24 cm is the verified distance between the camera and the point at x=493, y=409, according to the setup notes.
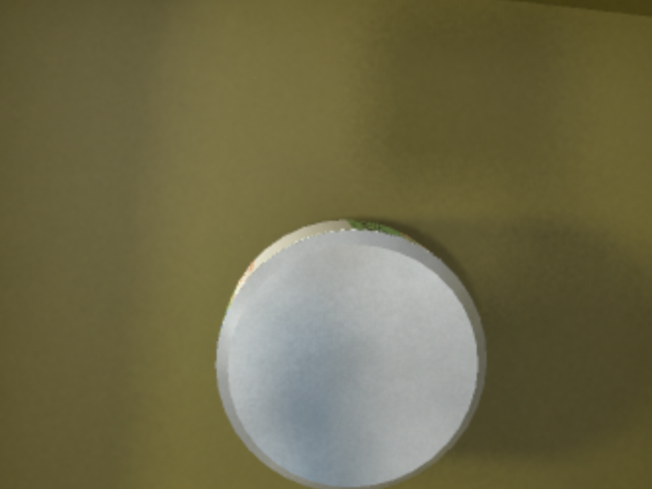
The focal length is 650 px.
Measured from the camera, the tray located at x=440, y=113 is 22.3 cm away.
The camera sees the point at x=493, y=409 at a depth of 24 cm.
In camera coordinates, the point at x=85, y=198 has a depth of 22 cm.
